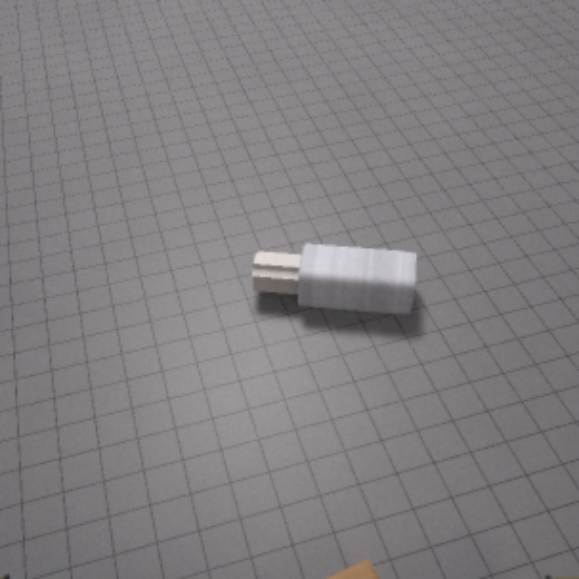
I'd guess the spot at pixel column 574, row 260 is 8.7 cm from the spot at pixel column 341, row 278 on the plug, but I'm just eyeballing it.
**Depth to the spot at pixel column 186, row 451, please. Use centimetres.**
17.8

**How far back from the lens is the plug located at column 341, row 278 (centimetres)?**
20.4

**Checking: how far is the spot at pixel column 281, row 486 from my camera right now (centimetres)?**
17

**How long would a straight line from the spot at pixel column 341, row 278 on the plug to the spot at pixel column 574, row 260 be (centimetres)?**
8.4

